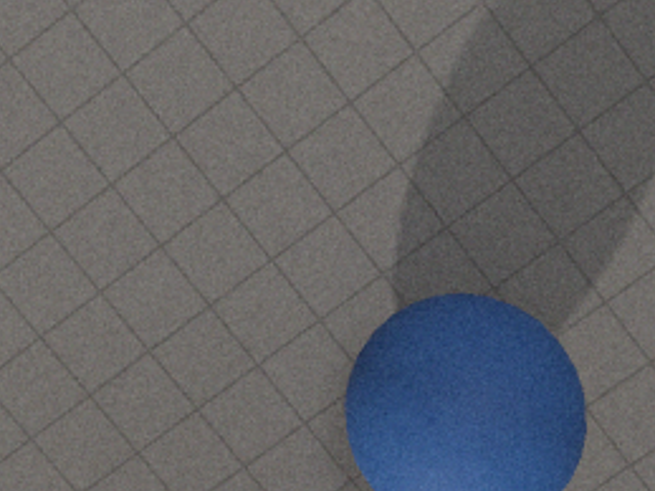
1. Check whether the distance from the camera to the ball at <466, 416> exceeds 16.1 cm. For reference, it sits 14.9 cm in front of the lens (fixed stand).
no
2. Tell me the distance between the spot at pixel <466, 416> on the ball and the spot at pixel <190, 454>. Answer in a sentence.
I get 5.3 cm.
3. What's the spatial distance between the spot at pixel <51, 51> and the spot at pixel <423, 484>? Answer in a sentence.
I get 8.1 cm.
